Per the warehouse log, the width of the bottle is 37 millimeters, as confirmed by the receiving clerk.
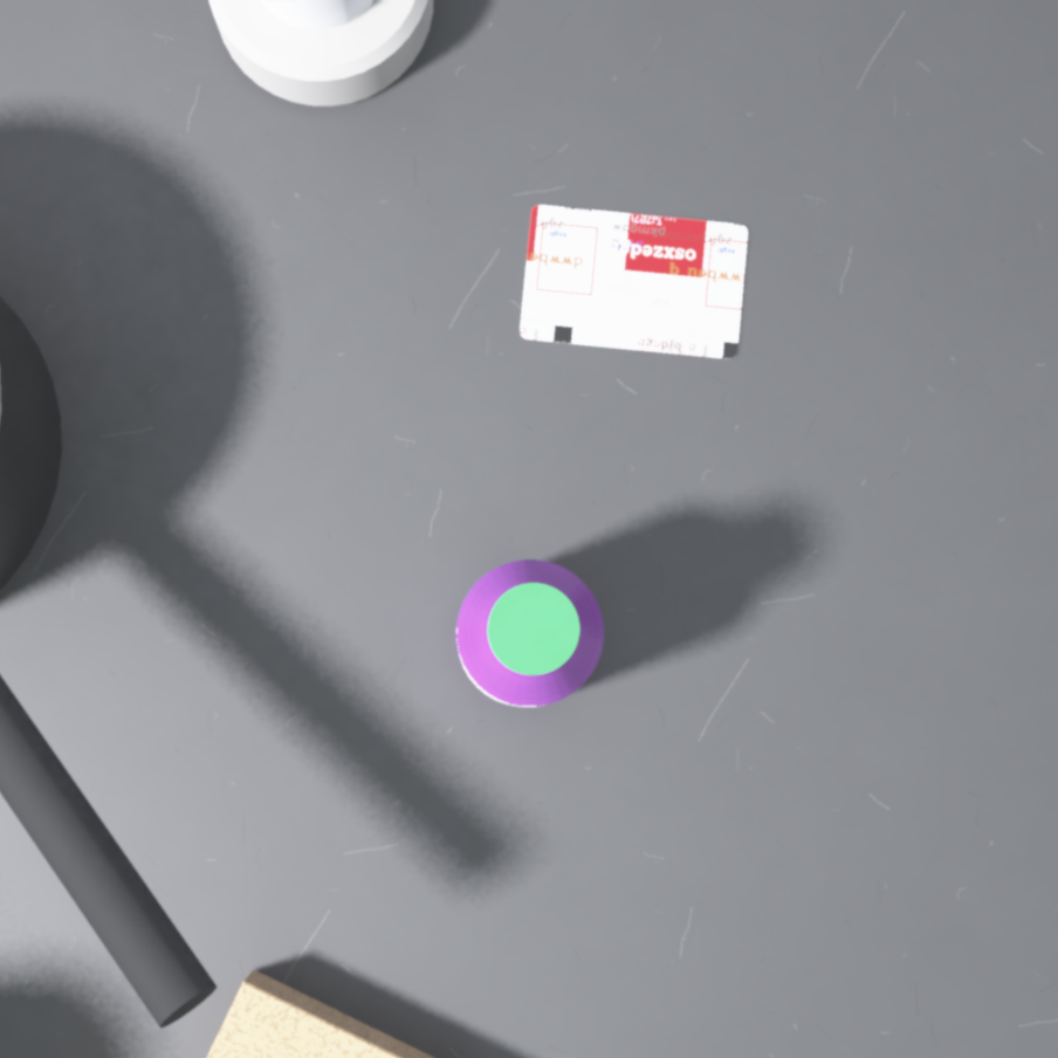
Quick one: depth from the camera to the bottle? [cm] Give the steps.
True size = 3.7 cm (given)
Opposite edges: (457, 633), (603, 633)
Size in the image = 603 - 457 = 146 px
Focal length: about 1680 px
Depth = focal length * true size / size in the image = 1680 * 3.7 / 146 = 42.6 cm
